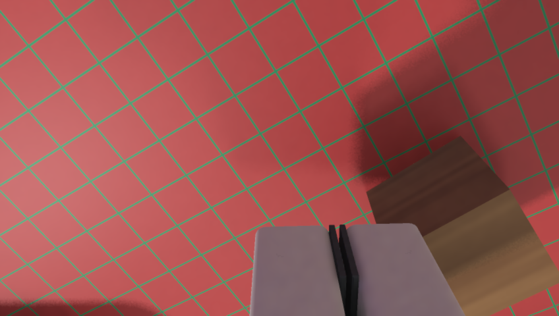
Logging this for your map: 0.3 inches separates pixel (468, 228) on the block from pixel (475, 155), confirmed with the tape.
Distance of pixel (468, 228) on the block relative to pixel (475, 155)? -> It comes to 0.3 inches.
